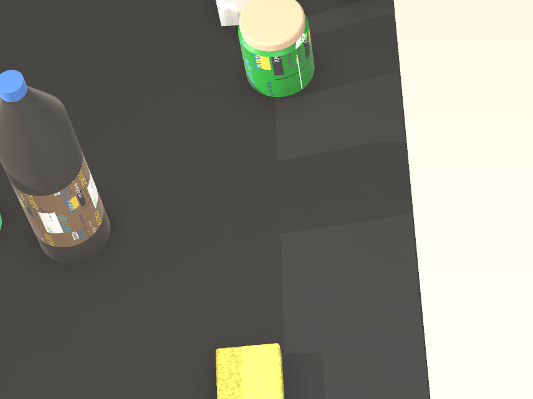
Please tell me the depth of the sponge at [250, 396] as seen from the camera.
Around 1.65 meters.
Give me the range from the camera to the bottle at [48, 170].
Around 1.64 meters.
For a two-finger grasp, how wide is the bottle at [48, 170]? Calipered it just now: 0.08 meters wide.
0.08 meters.
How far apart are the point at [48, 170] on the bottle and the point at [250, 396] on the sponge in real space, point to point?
Around 0.31 meters.
